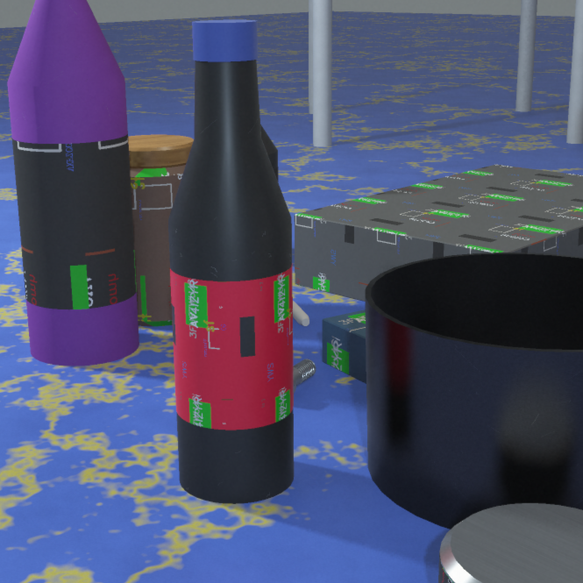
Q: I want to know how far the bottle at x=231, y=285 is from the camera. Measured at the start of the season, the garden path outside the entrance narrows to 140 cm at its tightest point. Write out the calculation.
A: Real size ≈ 23.2 cm
Edge pixels: (226, 20), (234, 503)
Apparent size = √((234 - 226)² + (503 - 20)²) = 483 px
Focal length ≈ 1070 px
Distance = focal length × real size / apparent size = 1070 × 23.2 / 483 = 51.4 cm
